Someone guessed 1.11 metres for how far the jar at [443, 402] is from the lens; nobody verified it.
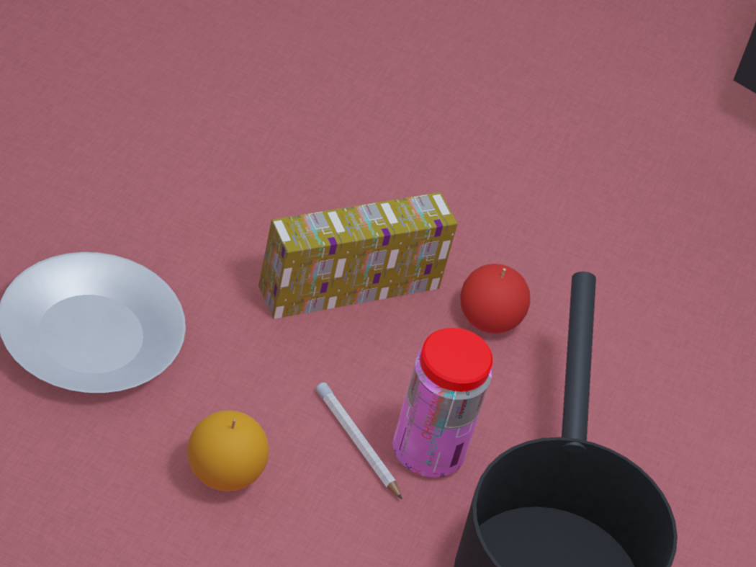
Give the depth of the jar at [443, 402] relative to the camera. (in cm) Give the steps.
Real size ≈ 6.3 cm
Edge pixels: (407, 390), (479, 414)
Apparent size = sqrt((479 - 407)^2 + (414 - 390)^2) = 76 px
Focal length ≈ 2200 px
Distance from the camera = focal length * real size / apparent size = 2200 * 6.3 / 76 = 182.4 cm
